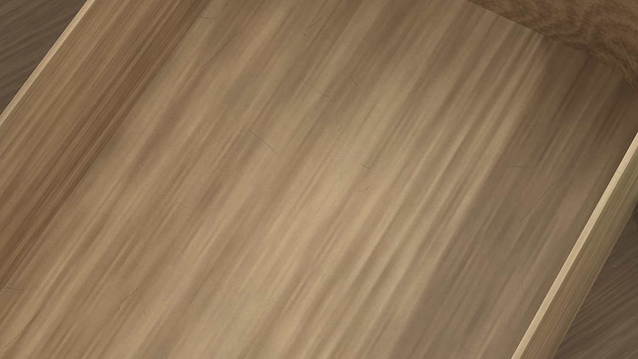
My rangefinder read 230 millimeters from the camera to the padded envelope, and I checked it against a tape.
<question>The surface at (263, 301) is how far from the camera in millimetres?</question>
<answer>673 millimetres</answer>
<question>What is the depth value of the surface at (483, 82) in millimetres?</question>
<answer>719 millimetres</answer>
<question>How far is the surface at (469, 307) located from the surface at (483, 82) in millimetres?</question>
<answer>91 millimetres</answer>
